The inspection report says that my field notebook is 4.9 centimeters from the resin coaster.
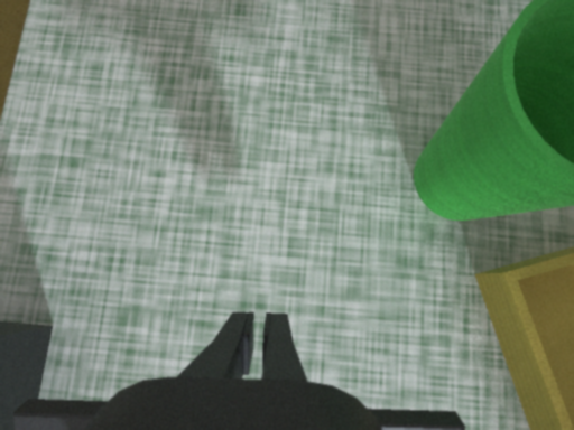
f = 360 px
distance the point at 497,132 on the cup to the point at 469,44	13.8 centimeters
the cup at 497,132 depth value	11.1 centimeters
